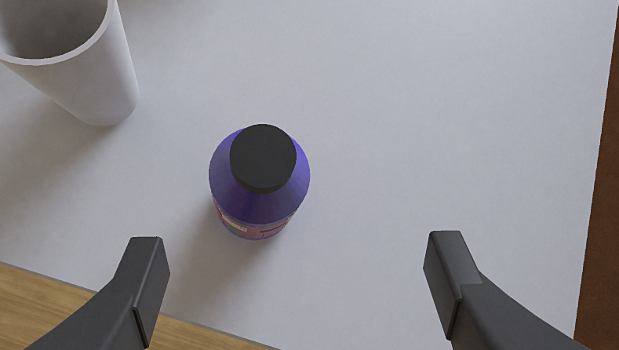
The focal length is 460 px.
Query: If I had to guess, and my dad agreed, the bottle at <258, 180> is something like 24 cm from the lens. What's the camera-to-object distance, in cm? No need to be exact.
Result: about 20 cm
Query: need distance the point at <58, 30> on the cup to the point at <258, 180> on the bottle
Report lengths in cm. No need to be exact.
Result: about 17 cm
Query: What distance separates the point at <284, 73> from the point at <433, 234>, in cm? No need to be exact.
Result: about 22 cm
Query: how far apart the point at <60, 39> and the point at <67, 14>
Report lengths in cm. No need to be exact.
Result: about 2 cm
